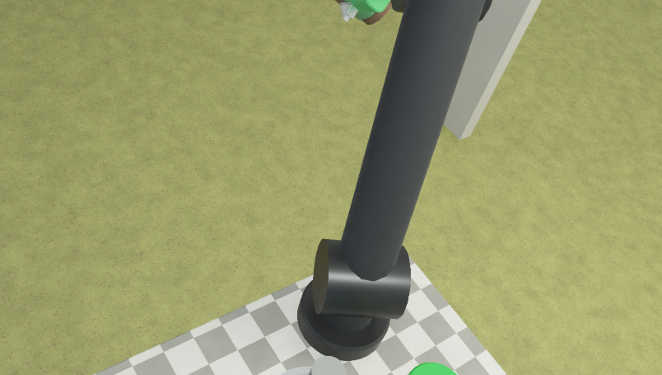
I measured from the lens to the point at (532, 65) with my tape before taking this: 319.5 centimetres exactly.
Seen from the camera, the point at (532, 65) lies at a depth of 319.5 centimetres.
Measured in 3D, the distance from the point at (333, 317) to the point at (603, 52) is 305.3 centimetres.
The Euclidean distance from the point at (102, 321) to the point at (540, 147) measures 188 centimetres.
